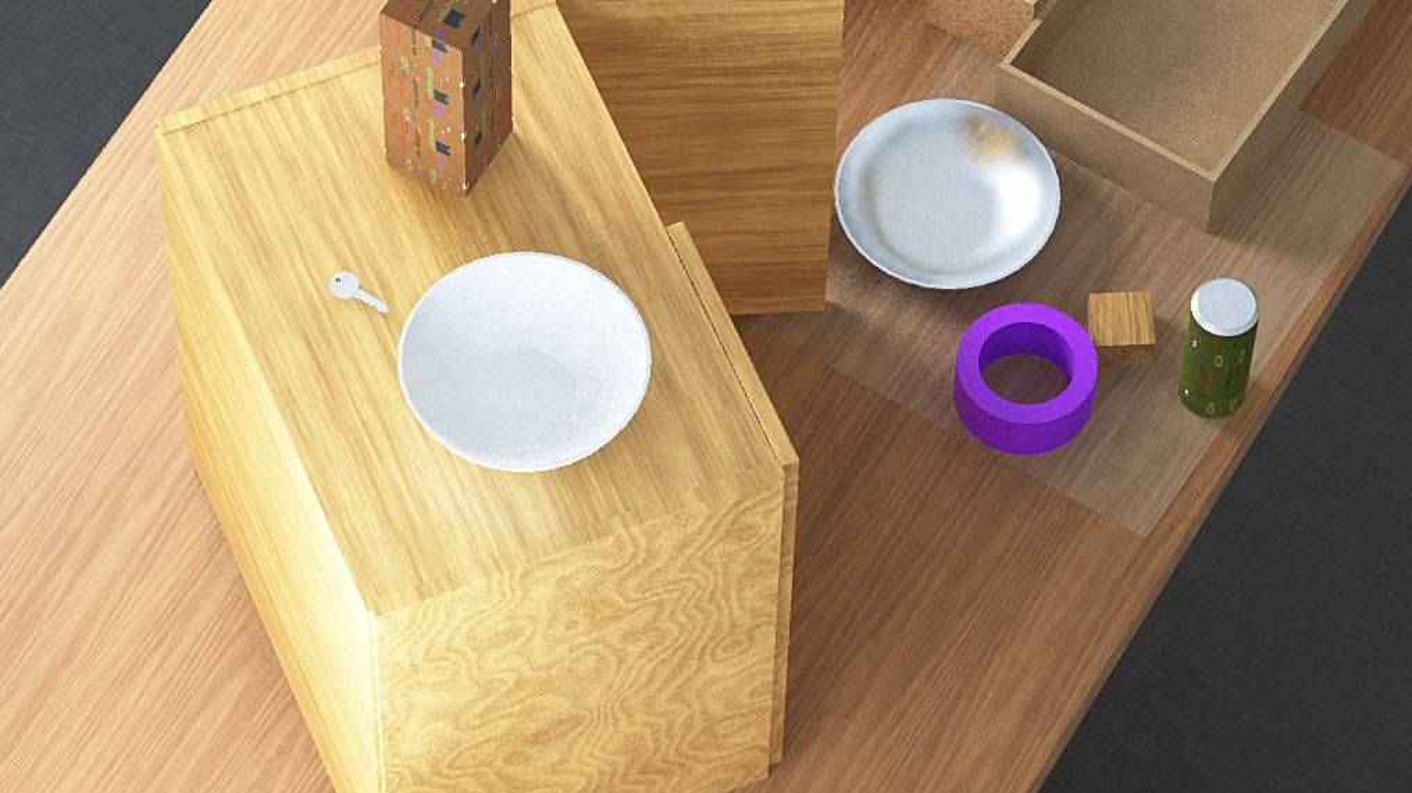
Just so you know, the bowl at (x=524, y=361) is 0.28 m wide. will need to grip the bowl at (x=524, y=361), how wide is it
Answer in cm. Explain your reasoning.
Actual size = 28.0 cm (your figure)
Answer: 28.0 cm
